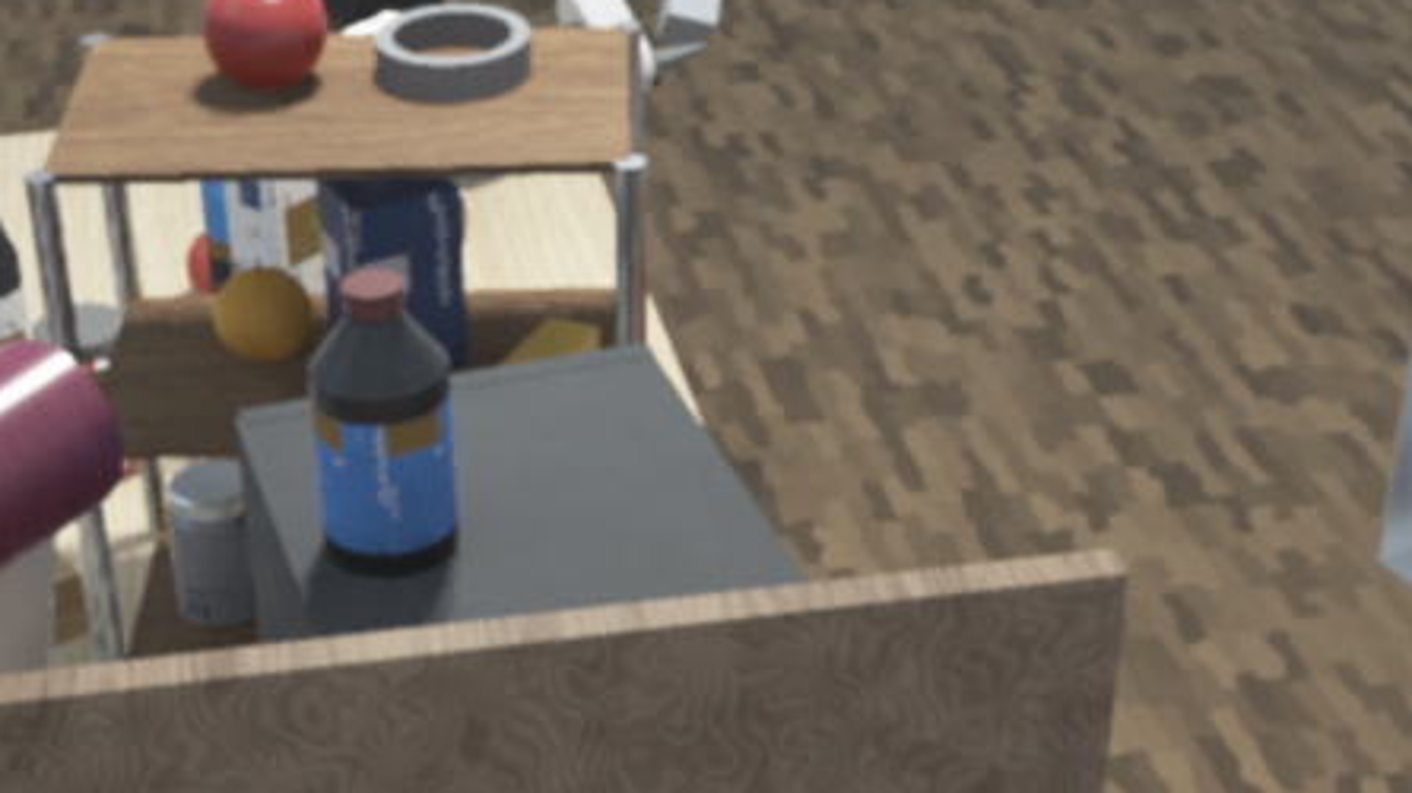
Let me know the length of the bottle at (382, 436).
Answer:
The true length of the bottle at (382, 436), not its pixel size, is 0.5 ft.
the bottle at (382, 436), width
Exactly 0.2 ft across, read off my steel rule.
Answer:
Width-wise, the bottle at (382, 436) comes in at 0.2 ft.
